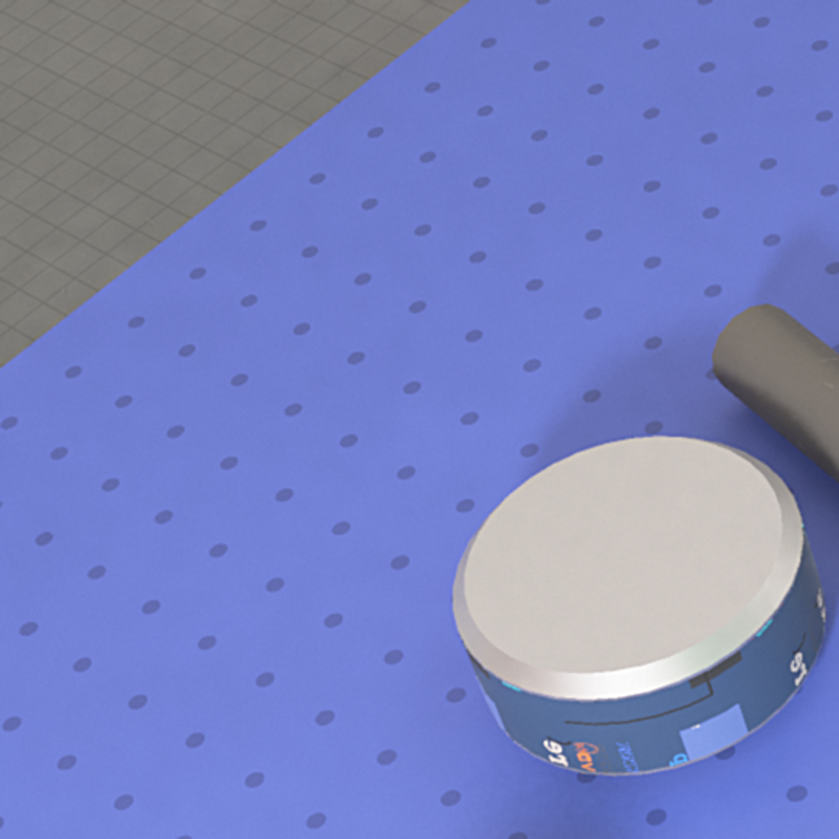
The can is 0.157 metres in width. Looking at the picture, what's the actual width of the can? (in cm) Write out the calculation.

Actual span ≈ 15.7 cm (from the question)
Answer: 15.7 cm
